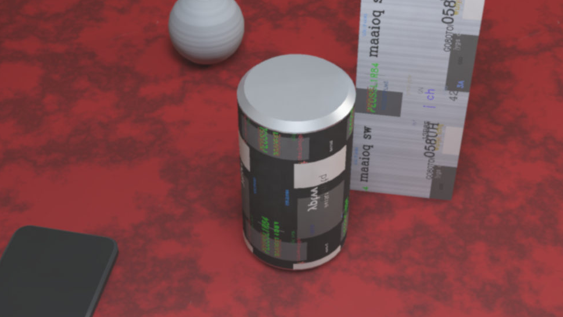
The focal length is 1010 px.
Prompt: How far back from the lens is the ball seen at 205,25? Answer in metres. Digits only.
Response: 0.73

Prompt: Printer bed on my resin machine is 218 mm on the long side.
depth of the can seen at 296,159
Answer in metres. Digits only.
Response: 0.554

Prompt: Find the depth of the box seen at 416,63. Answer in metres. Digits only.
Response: 0.593

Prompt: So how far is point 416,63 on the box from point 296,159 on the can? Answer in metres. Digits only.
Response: 0.098

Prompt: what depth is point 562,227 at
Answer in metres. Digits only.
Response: 0.649

